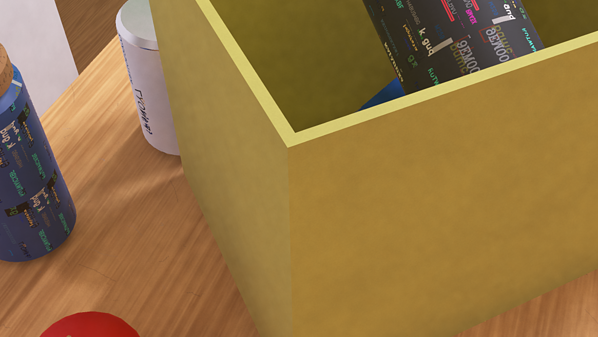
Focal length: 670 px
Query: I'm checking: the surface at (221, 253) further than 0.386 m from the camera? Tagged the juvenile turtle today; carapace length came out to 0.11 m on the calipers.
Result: Yes.
